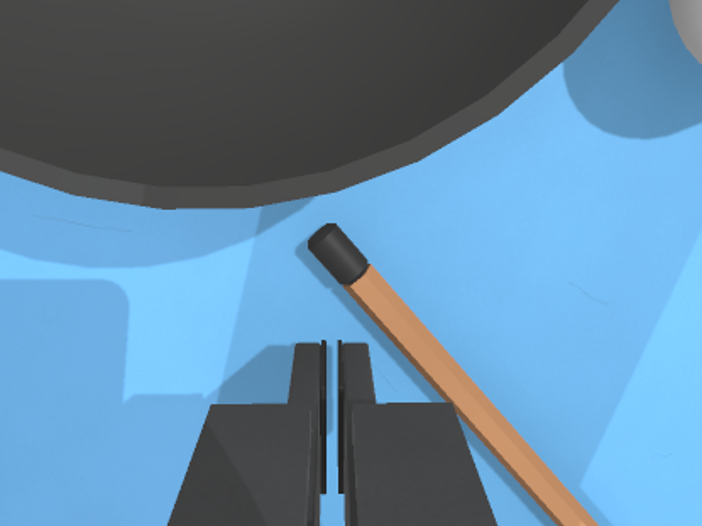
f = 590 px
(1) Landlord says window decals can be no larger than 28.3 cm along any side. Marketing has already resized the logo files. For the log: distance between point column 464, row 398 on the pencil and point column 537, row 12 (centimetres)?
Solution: 8.5 cm
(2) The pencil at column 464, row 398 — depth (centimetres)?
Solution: 13.7 cm
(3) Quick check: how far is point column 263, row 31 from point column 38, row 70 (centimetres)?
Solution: 3.9 cm
